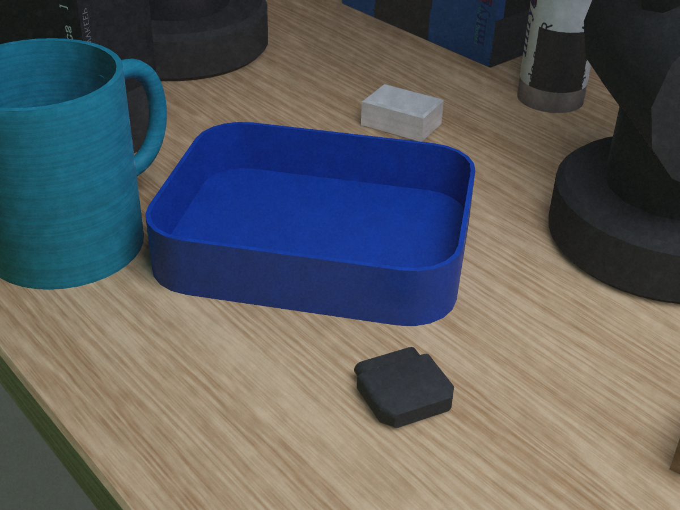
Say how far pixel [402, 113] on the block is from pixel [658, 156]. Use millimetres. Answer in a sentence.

A straight line from pixel [402, 113] on the block to pixel [658, 156] would be 203 millimeters long.

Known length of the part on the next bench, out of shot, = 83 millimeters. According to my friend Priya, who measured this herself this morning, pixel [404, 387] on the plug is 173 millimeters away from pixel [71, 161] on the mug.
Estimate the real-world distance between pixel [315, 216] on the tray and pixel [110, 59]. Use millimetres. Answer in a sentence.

A straight line from pixel [315, 216] on the tray to pixel [110, 59] would be 130 millimeters long.

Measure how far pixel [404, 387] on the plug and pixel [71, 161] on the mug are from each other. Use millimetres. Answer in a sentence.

In the real scene, pixel [404, 387] on the plug and pixel [71, 161] on the mug are separated by 173 millimeters, point to point.

